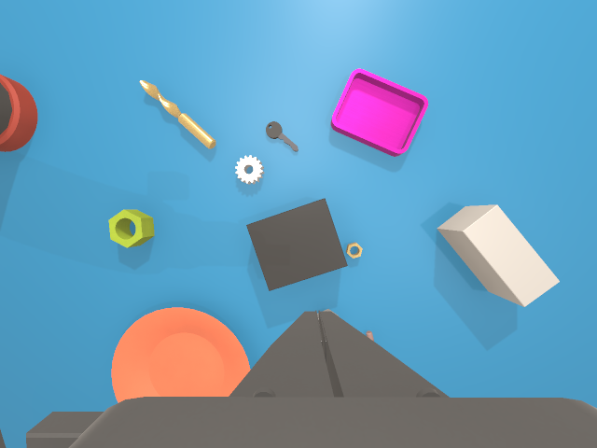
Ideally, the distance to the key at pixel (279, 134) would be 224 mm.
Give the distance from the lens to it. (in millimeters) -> Roughly 258 mm from the viewpoint.
